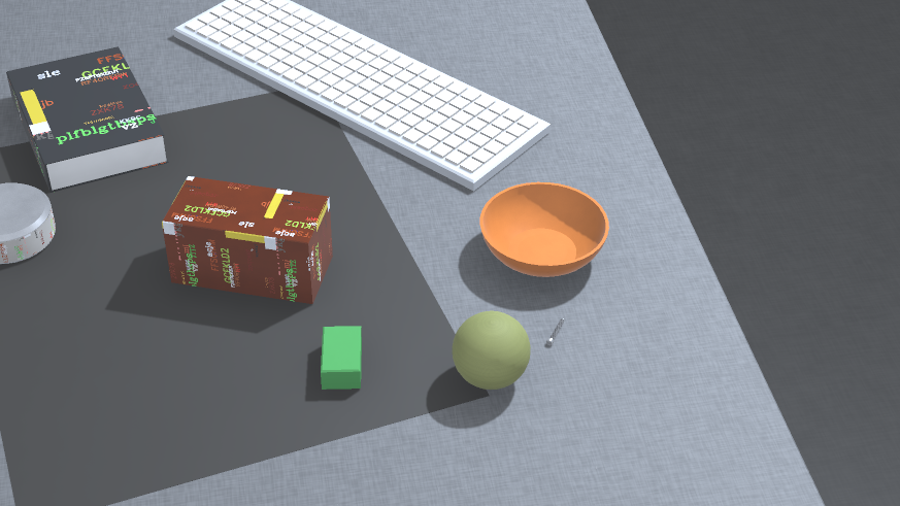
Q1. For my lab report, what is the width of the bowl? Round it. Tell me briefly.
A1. Approximately 12cm.

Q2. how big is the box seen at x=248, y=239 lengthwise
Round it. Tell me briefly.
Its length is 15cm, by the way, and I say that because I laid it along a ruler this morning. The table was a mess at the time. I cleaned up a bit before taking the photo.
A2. It's 15cm, as stated.

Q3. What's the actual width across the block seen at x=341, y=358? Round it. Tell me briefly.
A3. 3cm wide.

